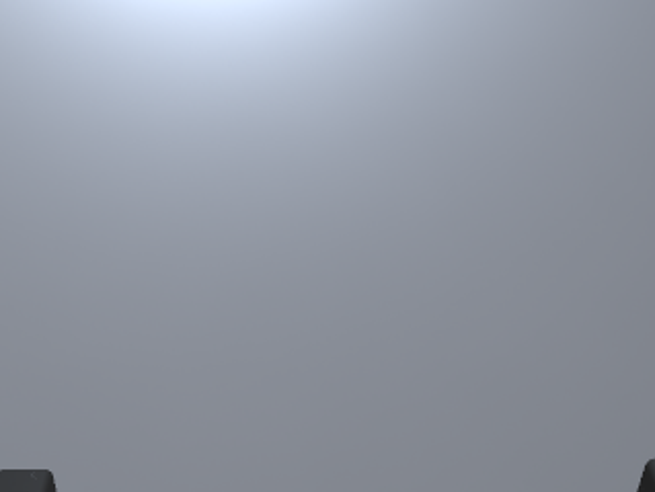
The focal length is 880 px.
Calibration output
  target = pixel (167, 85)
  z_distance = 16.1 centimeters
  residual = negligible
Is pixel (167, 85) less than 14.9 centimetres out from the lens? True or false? false
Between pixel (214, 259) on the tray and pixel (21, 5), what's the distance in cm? 5.7
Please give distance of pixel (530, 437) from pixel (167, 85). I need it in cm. 9.6
